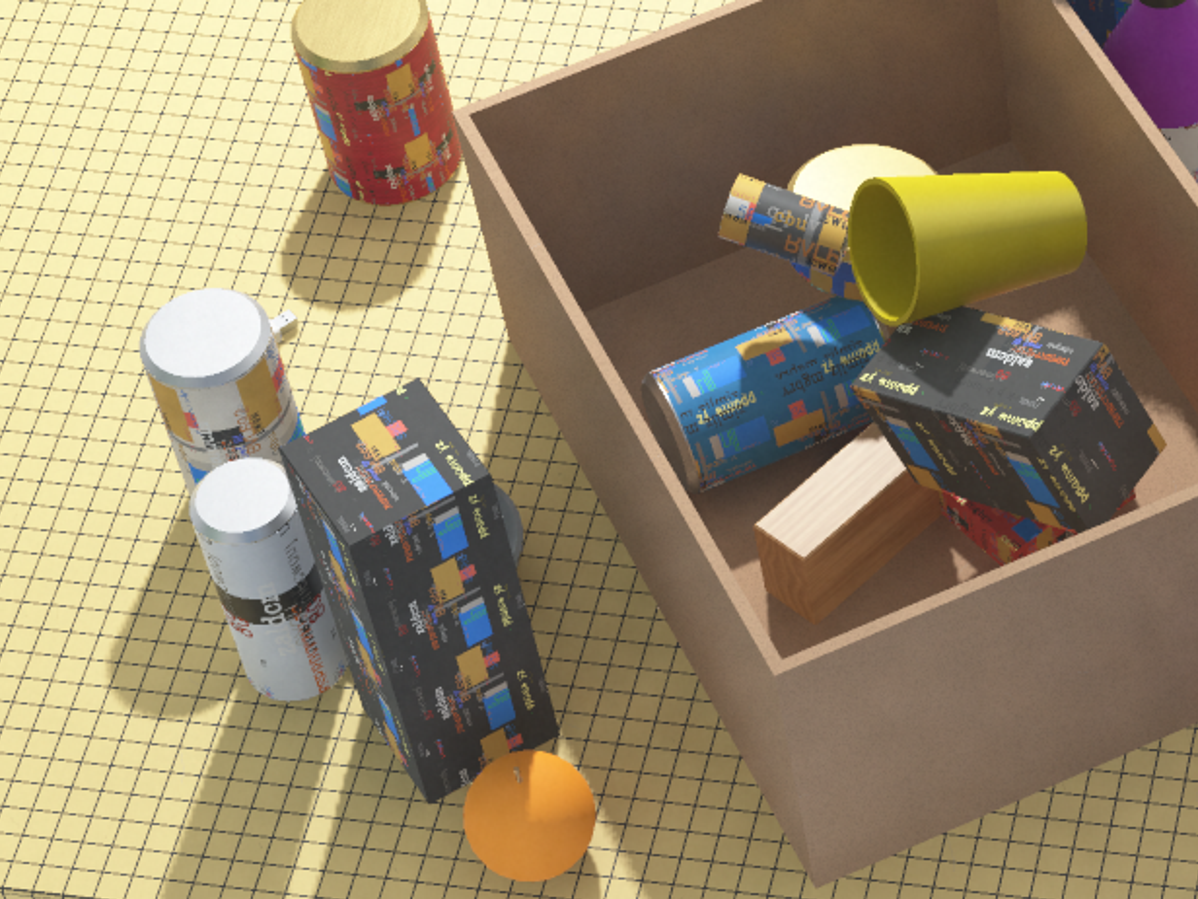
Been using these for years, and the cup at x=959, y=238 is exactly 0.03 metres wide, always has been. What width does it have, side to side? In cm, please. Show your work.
Real size = 3.0 cm (given)
Answer: 3.0 cm
